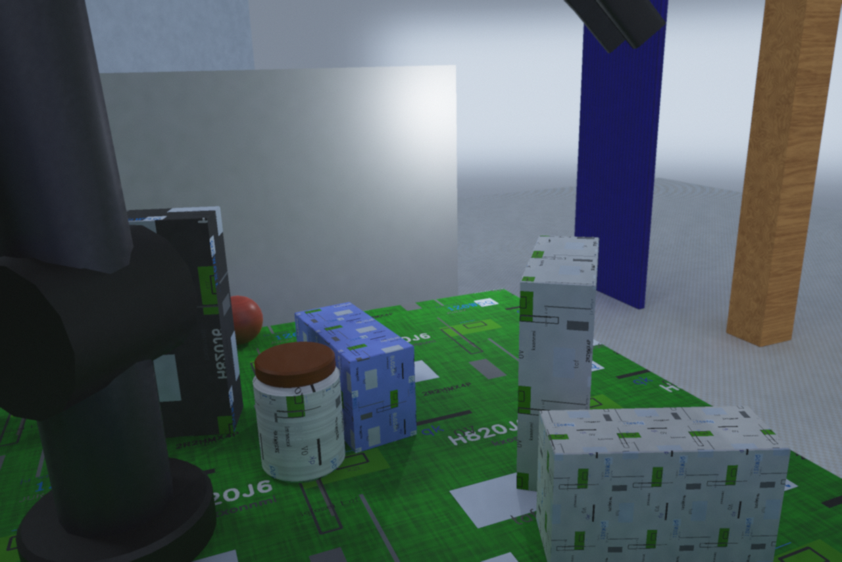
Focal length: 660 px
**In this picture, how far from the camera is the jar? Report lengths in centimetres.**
56.7 centimeters

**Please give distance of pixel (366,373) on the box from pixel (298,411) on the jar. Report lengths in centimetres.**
8 centimeters

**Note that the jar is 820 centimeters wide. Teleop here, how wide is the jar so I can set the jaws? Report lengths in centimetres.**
About 7.4 centimeters, going by the photo. Is 820 centimeters a typo?

